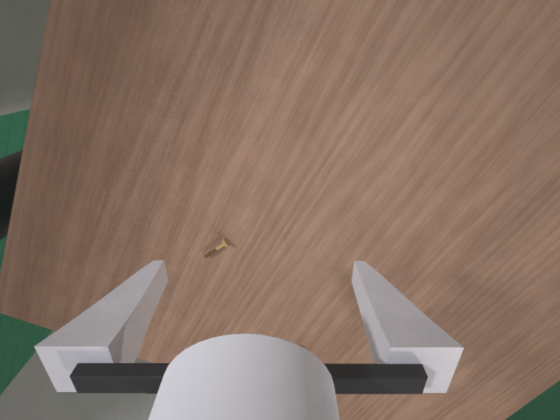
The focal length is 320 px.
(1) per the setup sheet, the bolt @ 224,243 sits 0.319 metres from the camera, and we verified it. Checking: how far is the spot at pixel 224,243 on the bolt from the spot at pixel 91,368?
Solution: 0.207 metres
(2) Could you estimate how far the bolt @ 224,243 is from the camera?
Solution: 0.319 metres
